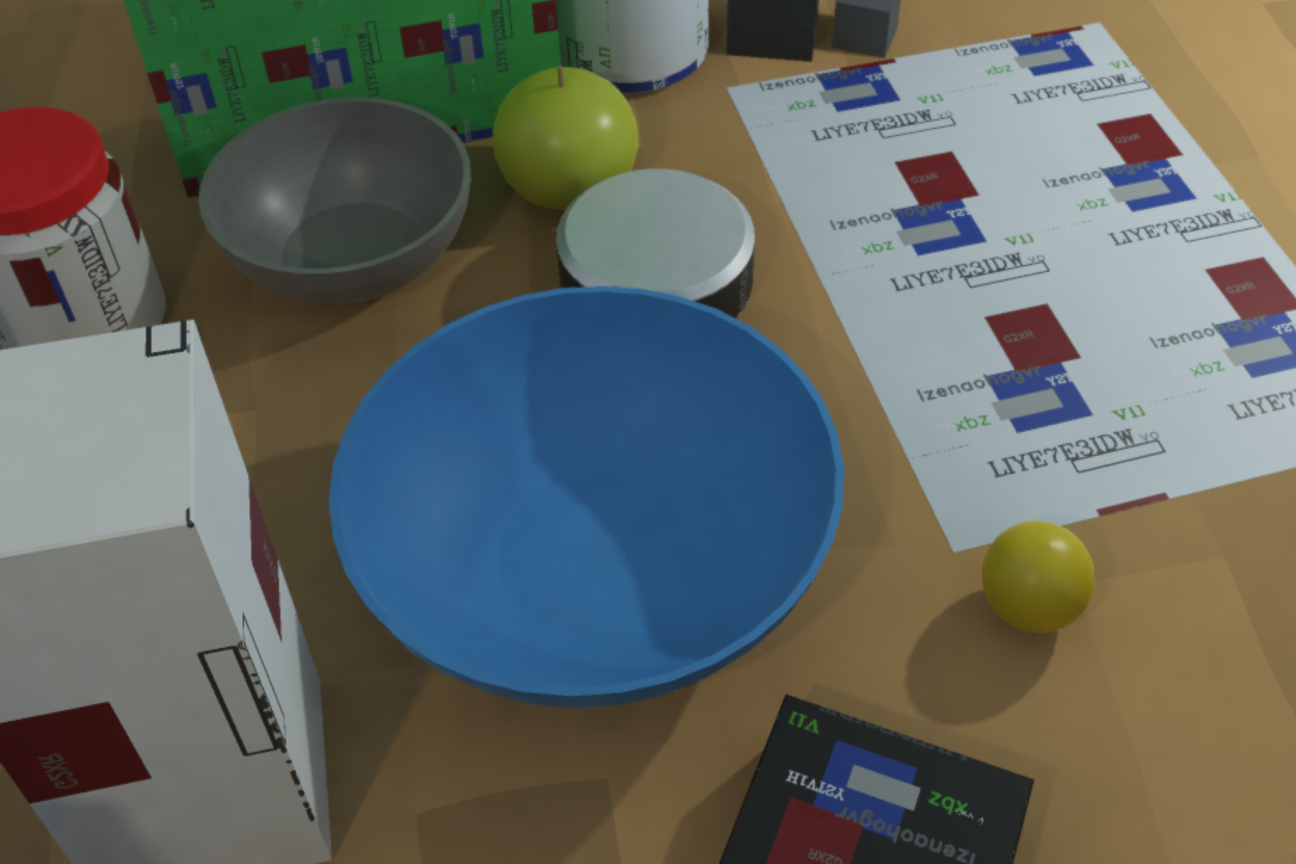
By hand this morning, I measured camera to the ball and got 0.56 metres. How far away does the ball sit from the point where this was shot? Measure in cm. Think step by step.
Distance from the camera = 56.0 cm, as given
No estimate is needed, so the answer is 56.0 cm.
